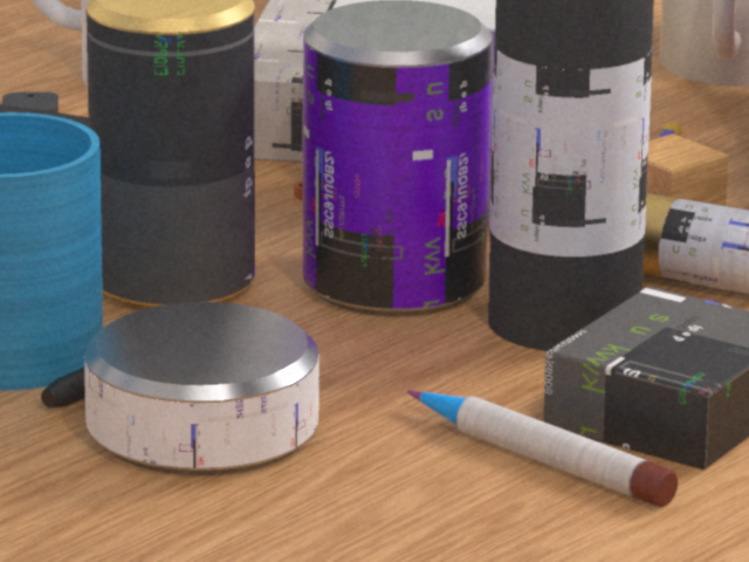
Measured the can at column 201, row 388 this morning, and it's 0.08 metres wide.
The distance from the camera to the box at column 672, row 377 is 1.21 metres.
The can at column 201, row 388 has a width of 0.08 metres.
